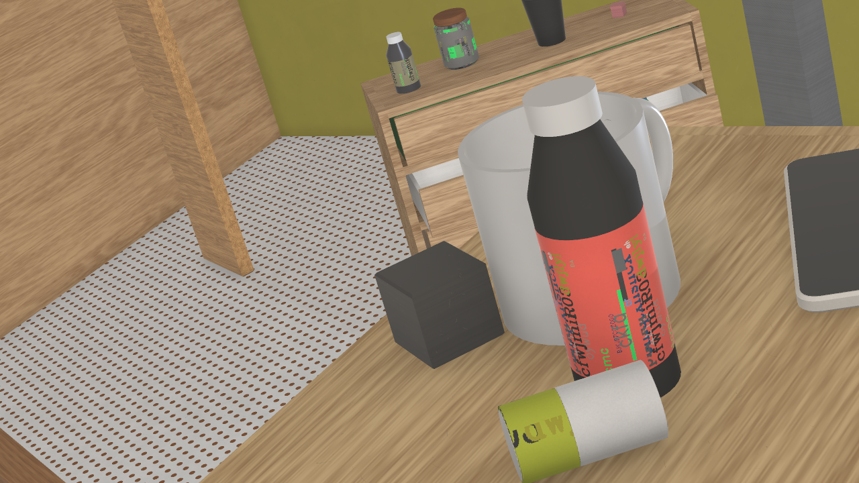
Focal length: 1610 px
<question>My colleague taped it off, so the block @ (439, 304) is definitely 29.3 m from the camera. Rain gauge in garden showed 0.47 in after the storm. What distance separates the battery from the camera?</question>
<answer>Roughly 24.8 in</answer>
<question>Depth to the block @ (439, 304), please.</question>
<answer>About 29.3 in, going by the photo. Is 29.3 m a typo?</answer>
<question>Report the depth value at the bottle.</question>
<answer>Roughly 25.4 in</answer>
